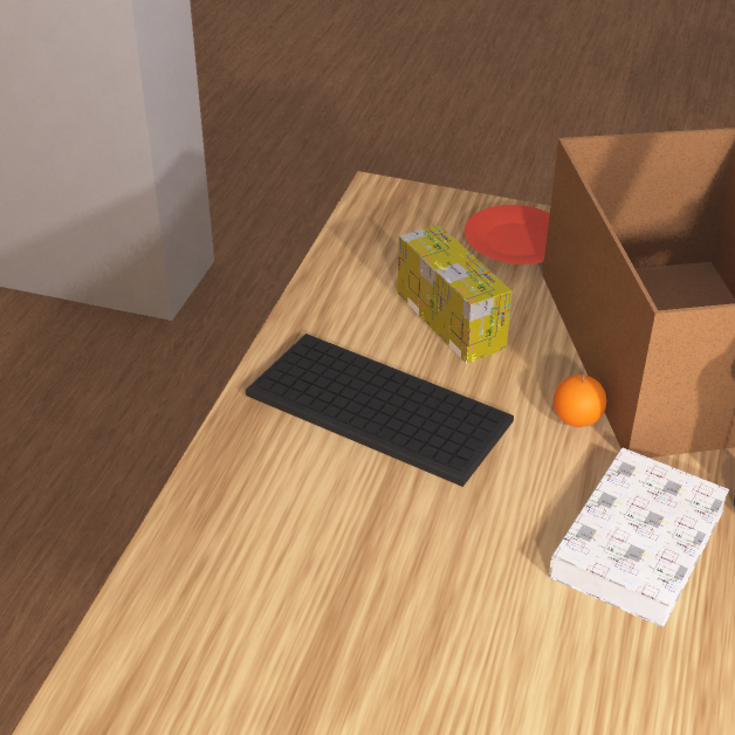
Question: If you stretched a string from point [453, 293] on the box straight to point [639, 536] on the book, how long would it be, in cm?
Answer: 41

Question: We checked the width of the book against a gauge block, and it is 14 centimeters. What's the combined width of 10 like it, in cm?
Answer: 140

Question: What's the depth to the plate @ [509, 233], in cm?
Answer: 185

